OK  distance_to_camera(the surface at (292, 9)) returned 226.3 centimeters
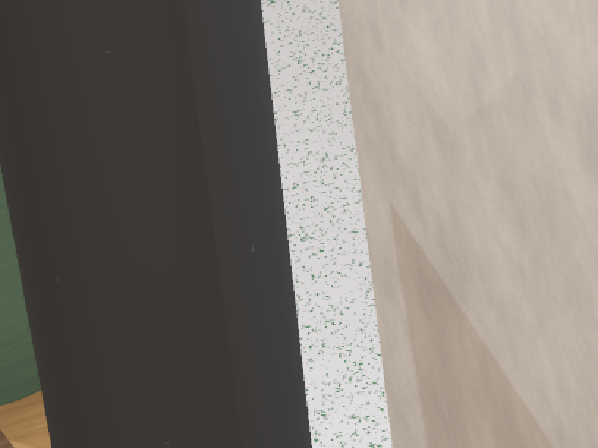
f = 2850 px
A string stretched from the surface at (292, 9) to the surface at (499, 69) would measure 105.6 centimeters.
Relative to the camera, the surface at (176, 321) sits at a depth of 42.2 centimeters.
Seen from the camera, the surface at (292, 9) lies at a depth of 226.3 centimeters.
